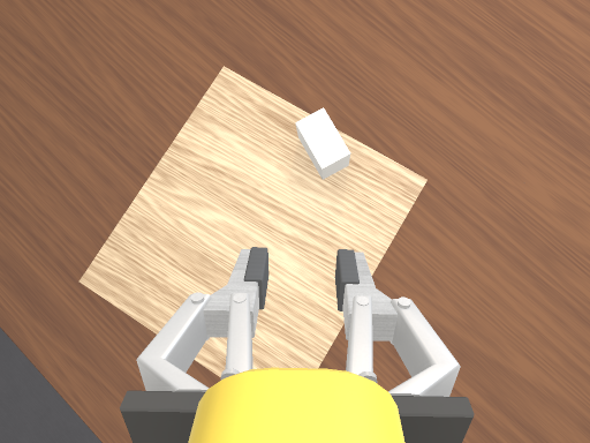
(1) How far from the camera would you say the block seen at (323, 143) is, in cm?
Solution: The block seen at (323, 143) sits about 40.1 cm away.
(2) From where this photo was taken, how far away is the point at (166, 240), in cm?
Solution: Its depth is about 44.8 cm.
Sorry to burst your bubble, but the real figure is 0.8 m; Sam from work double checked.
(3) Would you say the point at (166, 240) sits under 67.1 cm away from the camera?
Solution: No.
